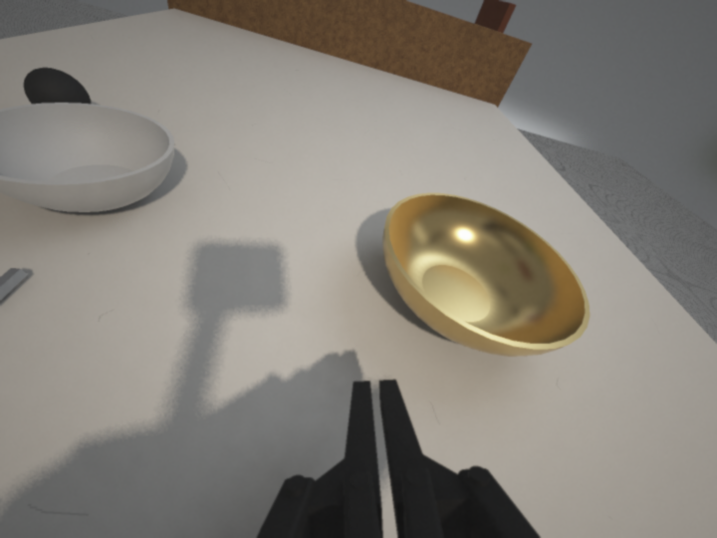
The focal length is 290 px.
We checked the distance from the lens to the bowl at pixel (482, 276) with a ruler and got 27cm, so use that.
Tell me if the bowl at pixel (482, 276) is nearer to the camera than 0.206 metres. no
